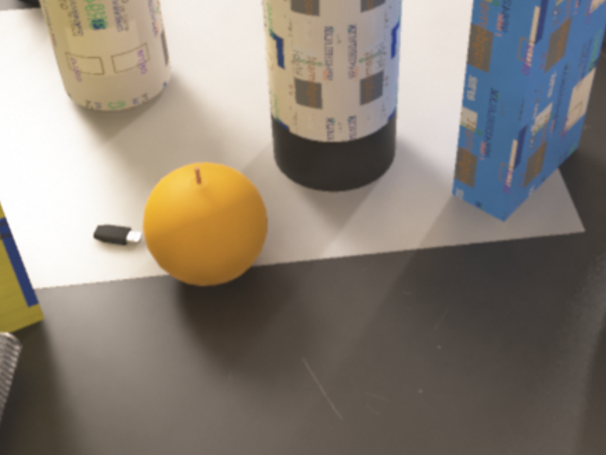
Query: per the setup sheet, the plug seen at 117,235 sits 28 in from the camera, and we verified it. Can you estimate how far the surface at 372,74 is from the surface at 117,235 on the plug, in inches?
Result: approximately 9 in
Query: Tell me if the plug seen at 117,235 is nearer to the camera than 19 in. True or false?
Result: false
